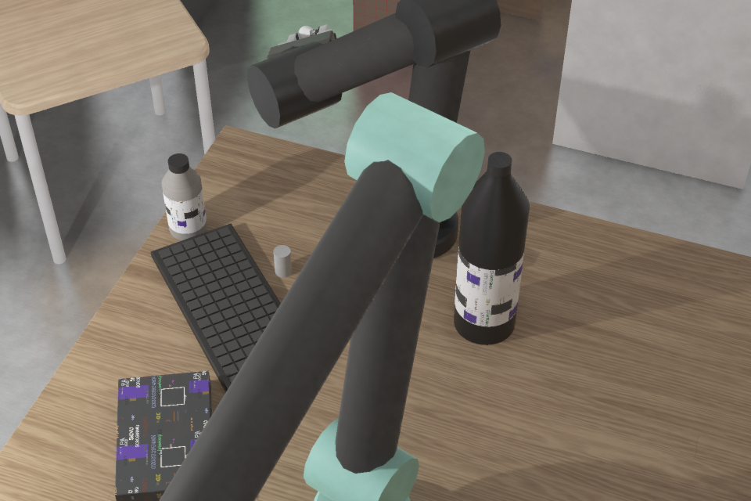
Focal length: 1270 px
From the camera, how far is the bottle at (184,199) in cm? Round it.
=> The depth is 186 cm.
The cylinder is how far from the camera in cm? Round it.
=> Roughly 184 cm from the viewpoint.
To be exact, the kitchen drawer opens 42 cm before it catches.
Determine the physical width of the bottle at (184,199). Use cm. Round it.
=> About 5 cm.
